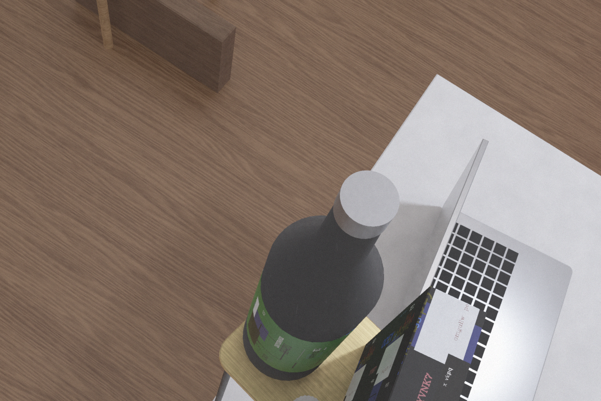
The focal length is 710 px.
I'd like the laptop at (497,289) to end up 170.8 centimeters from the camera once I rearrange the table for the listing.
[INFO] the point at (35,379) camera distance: 174.7 centimeters
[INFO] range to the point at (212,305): 188.9 centimeters
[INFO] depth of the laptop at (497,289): 98.8 centimeters
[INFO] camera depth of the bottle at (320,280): 40.9 centimeters
